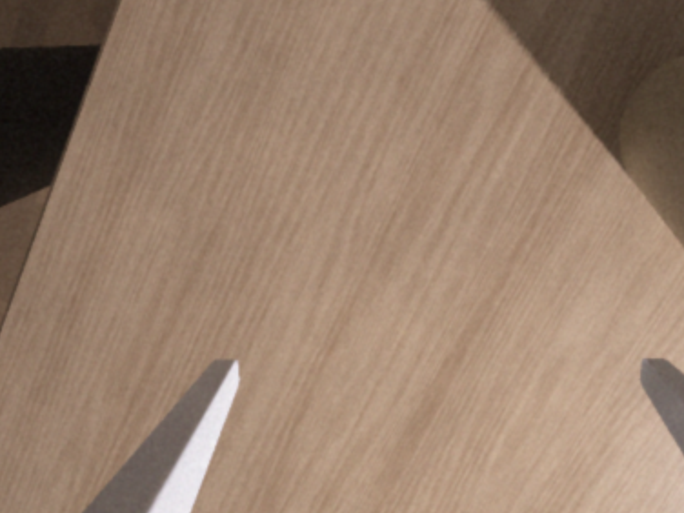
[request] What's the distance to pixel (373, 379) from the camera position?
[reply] Around 280 mm.
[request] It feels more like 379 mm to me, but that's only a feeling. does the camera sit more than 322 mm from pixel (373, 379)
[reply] Nope
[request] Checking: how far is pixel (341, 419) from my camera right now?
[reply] 287 mm from the camera.
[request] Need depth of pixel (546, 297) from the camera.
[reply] Estimated at 262 mm.
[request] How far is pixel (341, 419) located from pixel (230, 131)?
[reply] Around 128 mm, point to point.
